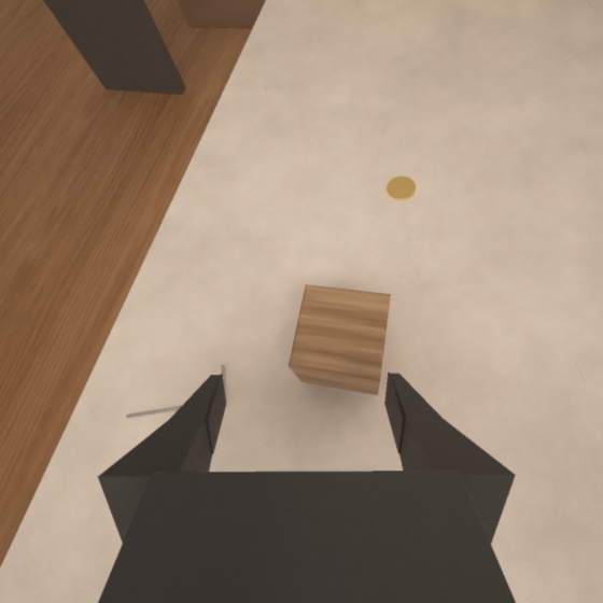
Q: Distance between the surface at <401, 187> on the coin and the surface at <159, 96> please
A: 138.1 cm
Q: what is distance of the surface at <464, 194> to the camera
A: 30.6 cm
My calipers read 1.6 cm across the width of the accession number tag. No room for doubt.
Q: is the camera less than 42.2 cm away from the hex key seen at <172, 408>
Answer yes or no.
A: yes
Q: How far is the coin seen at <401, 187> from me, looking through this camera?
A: 31.5 cm
